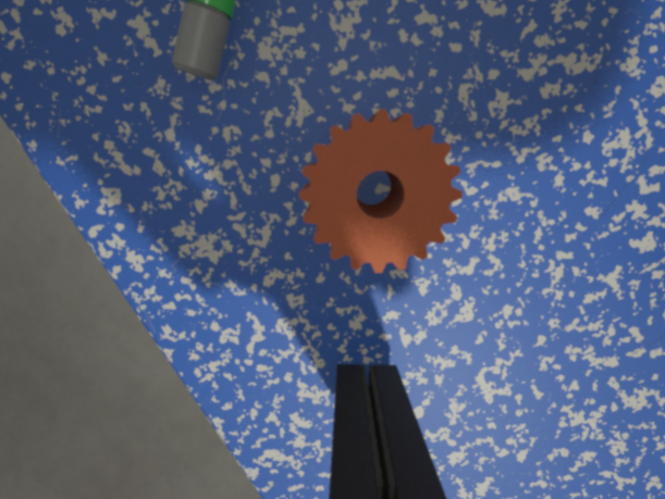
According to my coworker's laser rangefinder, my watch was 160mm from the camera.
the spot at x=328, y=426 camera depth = 122mm
